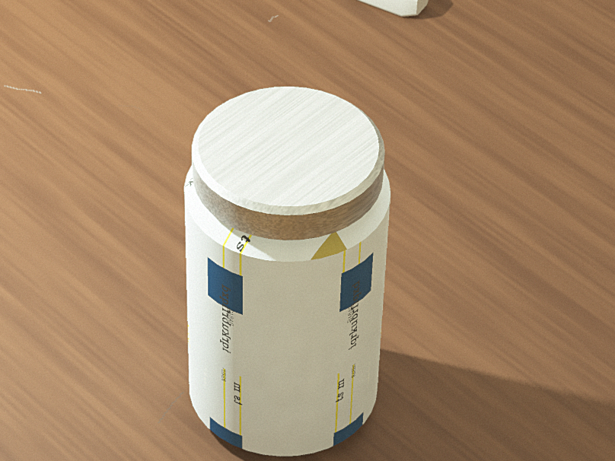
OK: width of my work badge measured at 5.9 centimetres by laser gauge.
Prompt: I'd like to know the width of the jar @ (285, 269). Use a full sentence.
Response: The true width of the jar @ (285, 269) is 6.7 centimetres.

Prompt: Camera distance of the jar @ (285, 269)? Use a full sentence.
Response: The jar @ (285, 269) sits 70.8 centimetres from the camera.

